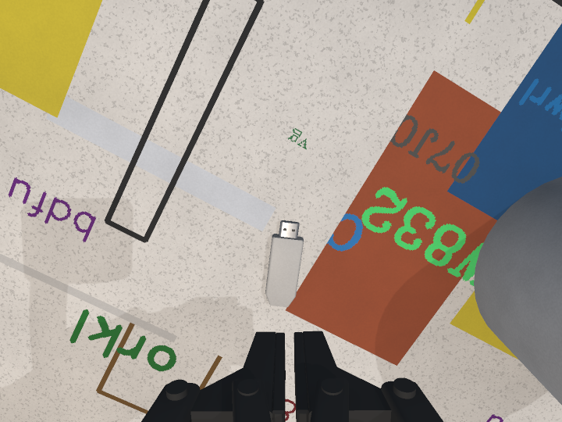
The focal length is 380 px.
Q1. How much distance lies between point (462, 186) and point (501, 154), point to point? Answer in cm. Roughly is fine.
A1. Roughly 2 centimetres.

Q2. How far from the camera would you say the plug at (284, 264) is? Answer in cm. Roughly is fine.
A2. Roughly 16 centimetres.

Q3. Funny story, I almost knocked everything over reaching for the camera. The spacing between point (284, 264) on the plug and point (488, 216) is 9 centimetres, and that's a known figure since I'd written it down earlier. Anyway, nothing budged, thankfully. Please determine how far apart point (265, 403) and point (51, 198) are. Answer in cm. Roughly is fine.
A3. Roughly 14 centimetres.

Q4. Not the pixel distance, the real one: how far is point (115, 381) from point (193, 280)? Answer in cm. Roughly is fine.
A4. Roughly 7 centimetres.

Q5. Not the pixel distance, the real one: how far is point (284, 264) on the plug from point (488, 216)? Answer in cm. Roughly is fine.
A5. 9 centimetres.

